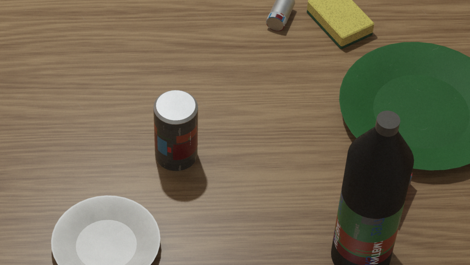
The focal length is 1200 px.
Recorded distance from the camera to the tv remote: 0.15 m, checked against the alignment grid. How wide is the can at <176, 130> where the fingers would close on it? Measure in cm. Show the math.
Distance ≈ 179.0 cm
Endpoints: (154, 130), (197, 130)
Size in pixels = 197 − 154 = 43 px
Actual size = distance × size in pixels / focal length = 179.0 × 43 / 1200 = 6.4 cm
